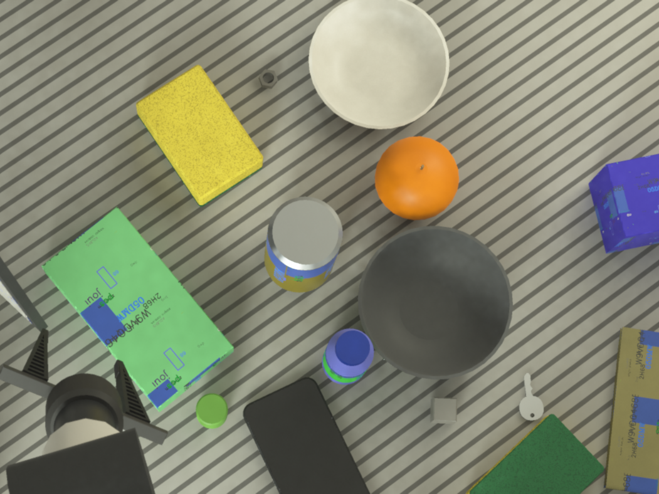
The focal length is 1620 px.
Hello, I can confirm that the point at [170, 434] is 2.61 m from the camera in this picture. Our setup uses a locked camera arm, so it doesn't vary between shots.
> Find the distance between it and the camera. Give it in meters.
That's 2.61 m.
